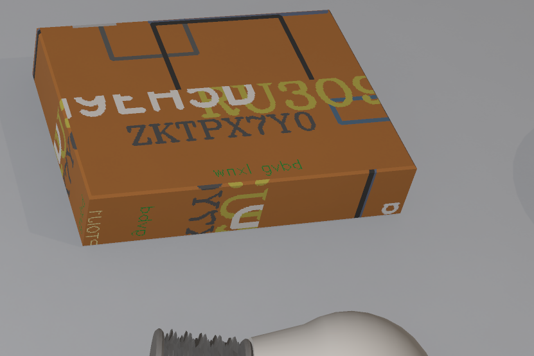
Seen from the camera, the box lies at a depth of 442 mm.
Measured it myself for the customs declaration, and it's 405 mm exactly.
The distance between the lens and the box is 405 mm.
